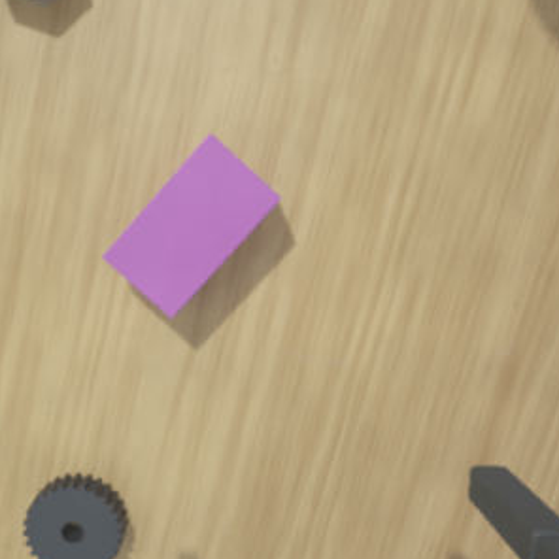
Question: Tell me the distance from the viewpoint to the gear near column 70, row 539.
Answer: It's 25 cm away.

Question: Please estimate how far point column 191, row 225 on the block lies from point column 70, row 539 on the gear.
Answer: 15.1 cm or so.

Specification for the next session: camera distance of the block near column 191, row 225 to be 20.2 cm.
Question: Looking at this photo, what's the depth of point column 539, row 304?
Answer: Approximately 25.8 cm.

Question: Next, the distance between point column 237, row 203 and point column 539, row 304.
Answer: approx 13.7 cm

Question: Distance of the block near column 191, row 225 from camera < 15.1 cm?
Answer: No.

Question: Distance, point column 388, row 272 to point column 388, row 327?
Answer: Estimated: 2.4 cm.

